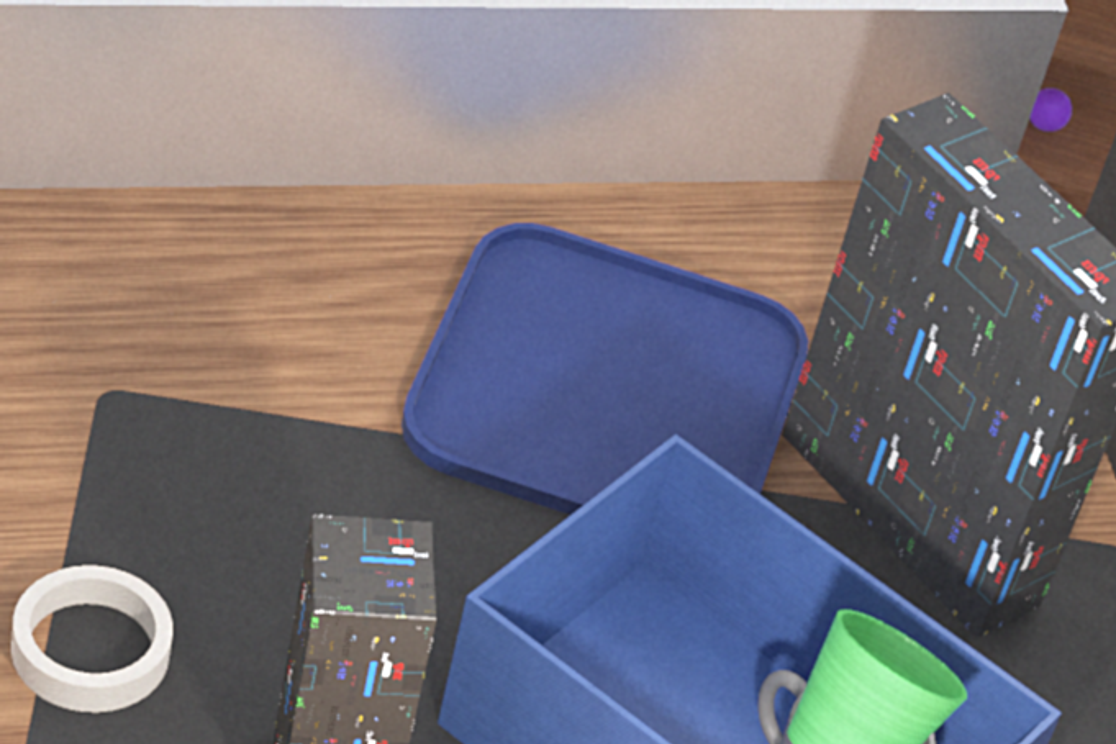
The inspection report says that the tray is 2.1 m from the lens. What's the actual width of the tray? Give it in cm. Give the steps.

Distance from the camera ≈ 210.0 cm (your figure)
Edge pixels: (438, 331), (778, 440)
Span in the image = √((778 - 438)² + (440 - 331)²) = 357 px
Focal length ≈ 3400 px
Real span = distance from the camera × span in the image / focal length = 210.0 × 357 / 3400 = 22.1 cm
